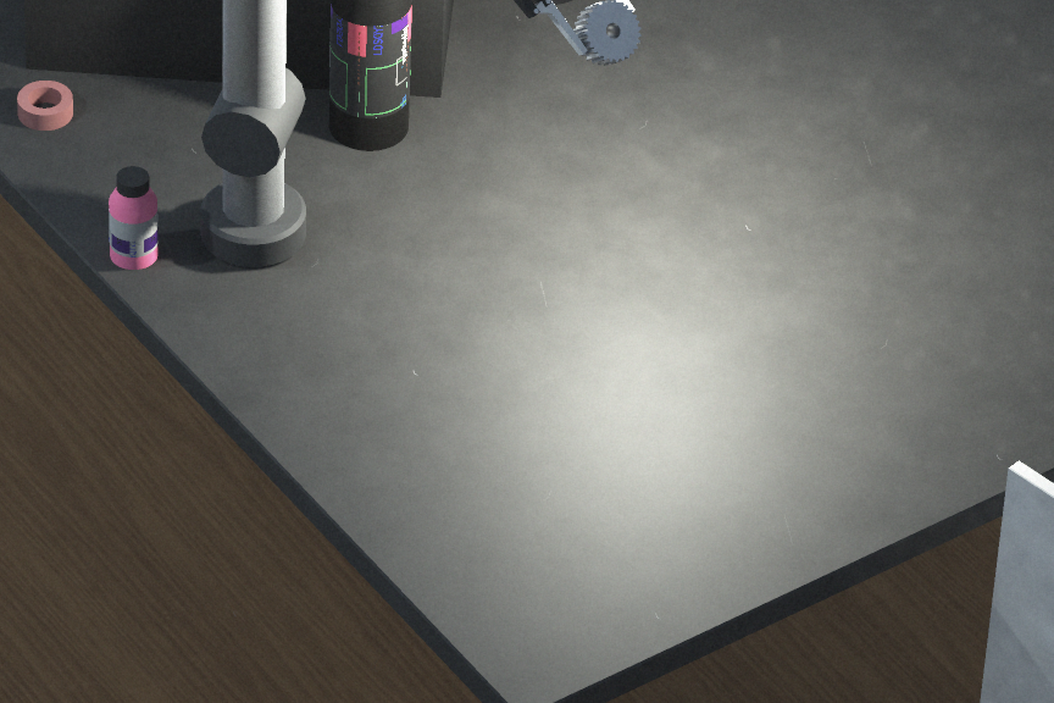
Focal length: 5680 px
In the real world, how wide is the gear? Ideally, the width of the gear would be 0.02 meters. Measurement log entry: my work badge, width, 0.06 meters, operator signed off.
approx. 0.06 meters
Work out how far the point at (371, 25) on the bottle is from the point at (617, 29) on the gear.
approx. 0.35 meters
